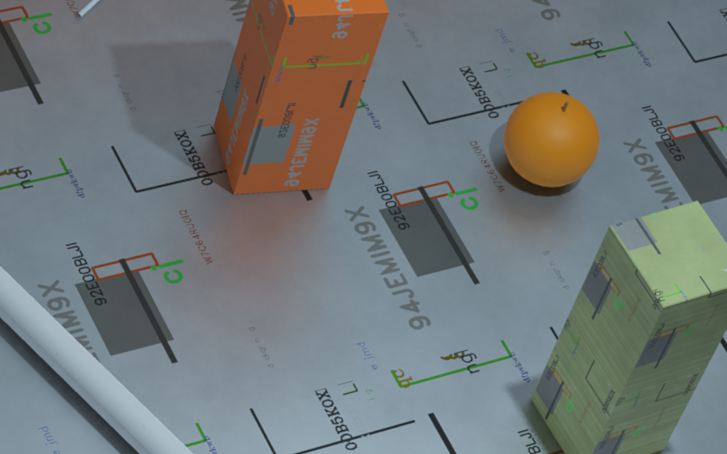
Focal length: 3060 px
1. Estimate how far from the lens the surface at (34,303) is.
2.09 meters.
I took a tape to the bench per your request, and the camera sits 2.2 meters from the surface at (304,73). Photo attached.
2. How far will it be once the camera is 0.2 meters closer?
2 meters.
